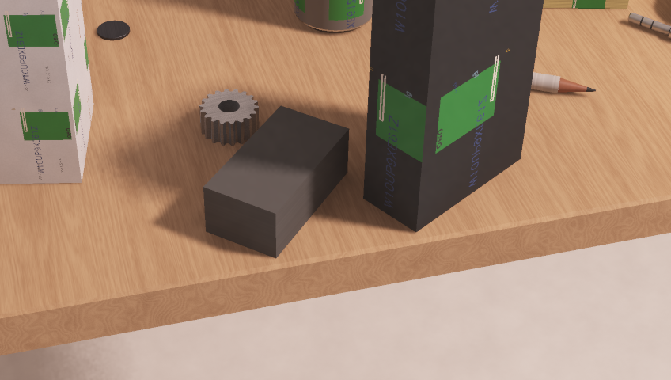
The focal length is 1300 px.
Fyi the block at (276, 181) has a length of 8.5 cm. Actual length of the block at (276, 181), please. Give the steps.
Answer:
Physical size ≈ 8.5 cm (your figure)
So the length is 8.5 cm.
